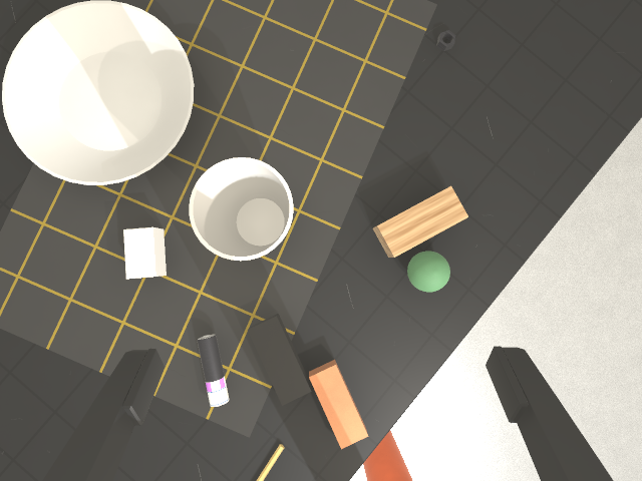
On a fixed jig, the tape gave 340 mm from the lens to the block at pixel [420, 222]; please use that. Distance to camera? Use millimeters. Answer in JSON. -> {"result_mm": 340}
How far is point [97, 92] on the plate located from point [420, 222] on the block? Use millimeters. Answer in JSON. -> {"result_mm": 348}
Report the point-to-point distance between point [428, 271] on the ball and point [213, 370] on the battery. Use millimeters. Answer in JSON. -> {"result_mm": 221}
